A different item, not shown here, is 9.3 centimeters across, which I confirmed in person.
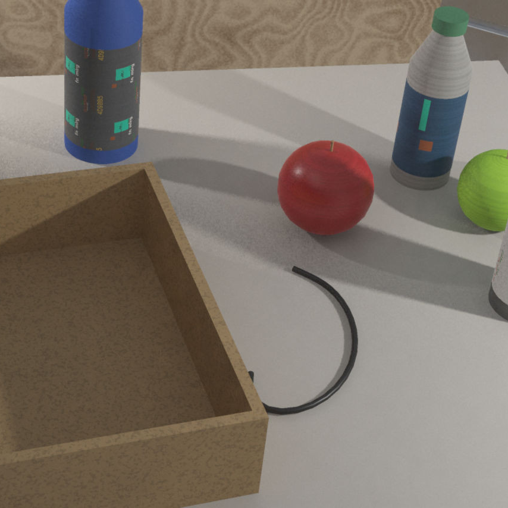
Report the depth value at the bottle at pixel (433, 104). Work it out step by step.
Actual size ≈ 5.5 cm
Opposite edges: (404, 91), (465, 104)
Size in pixels = √((465 − 404)² + (104 − 91)²) = 62 px
Focal length ≈ 1340 px
Depth = focal length × actual size / size in pixels = 1340 × 5.5 / 62 = 118.9 cm
